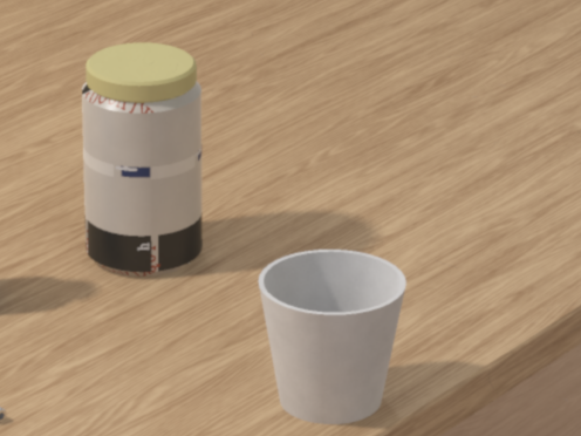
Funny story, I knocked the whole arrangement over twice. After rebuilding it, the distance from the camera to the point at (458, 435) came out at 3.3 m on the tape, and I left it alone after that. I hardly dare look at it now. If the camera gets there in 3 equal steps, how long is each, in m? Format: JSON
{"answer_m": 1.1}
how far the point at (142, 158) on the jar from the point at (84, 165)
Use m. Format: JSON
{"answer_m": 0.05}
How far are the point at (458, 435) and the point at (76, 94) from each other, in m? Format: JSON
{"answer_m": 1.13}
